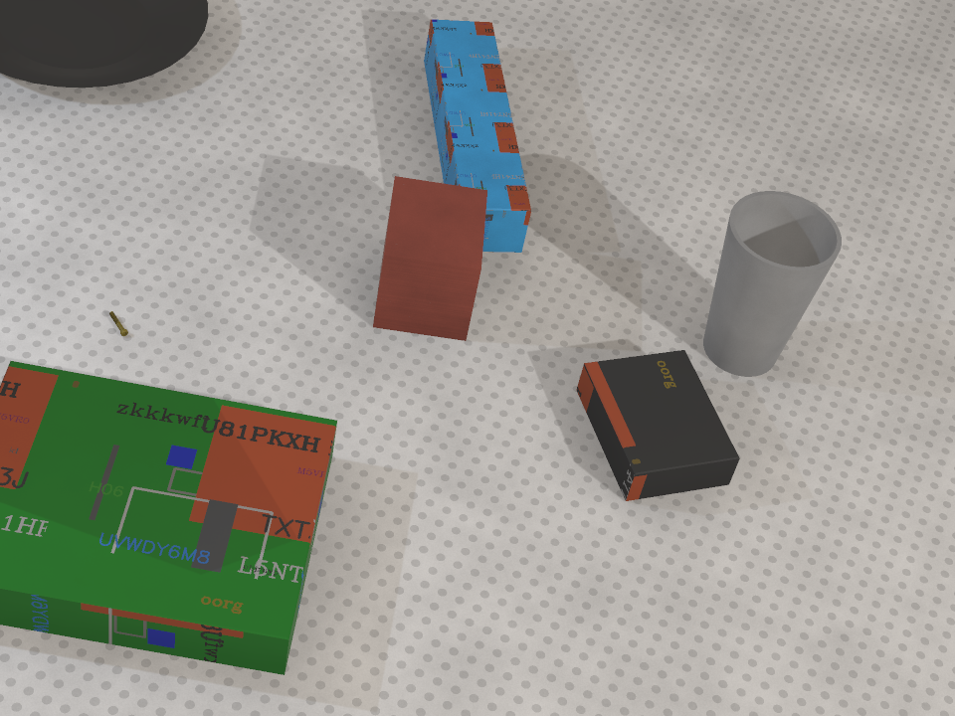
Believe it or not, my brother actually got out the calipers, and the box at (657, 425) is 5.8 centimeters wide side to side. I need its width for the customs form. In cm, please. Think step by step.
True size = 5.8 cm (your figure)
There's nothing to calculate: the width is 5.8 cm.
